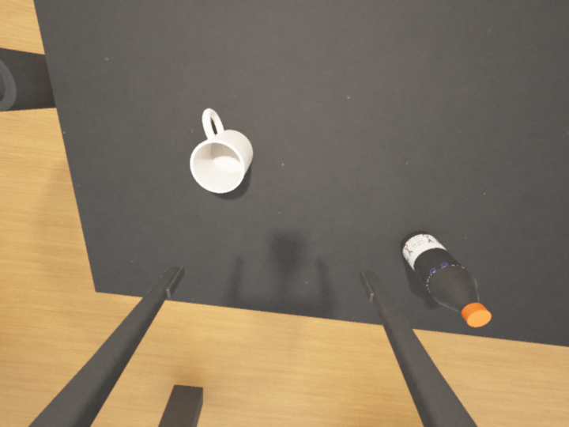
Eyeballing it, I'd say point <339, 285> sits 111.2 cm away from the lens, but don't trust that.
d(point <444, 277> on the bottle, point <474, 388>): 230.2 cm
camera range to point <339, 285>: 55.7 cm
